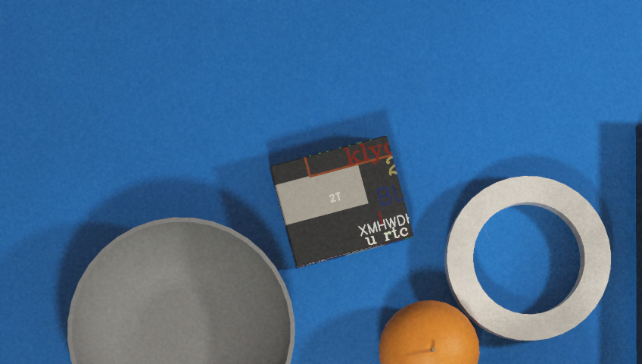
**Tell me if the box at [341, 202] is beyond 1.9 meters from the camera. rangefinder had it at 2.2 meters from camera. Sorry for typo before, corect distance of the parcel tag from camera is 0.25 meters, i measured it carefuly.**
yes

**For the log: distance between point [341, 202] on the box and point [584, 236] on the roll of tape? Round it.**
0.2 meters

